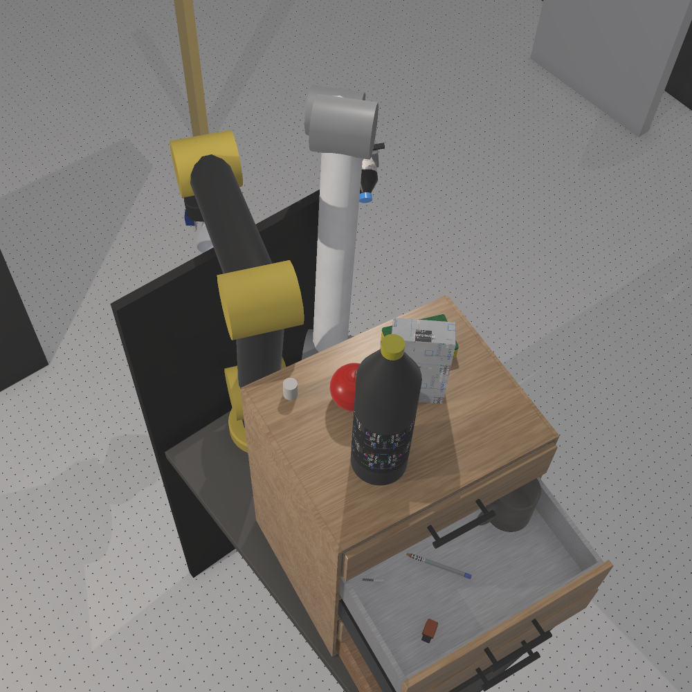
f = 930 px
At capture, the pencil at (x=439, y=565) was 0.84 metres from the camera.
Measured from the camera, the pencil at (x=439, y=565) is 0.84 metres away.
